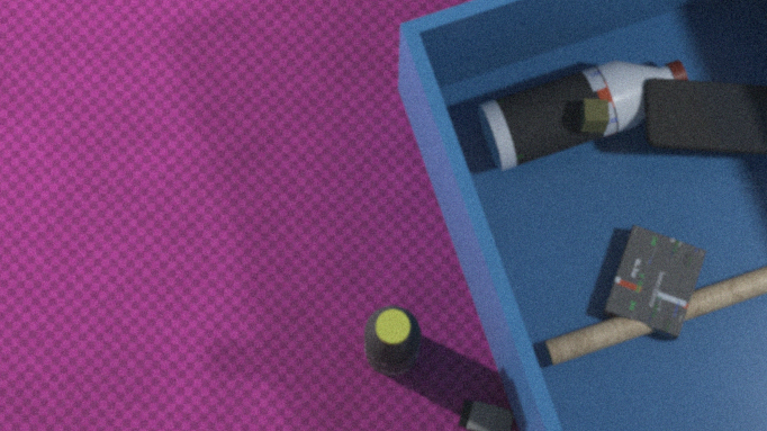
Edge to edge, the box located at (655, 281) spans 0.08 metres.
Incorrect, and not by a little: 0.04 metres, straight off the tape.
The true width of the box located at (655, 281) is 0.04 metres.
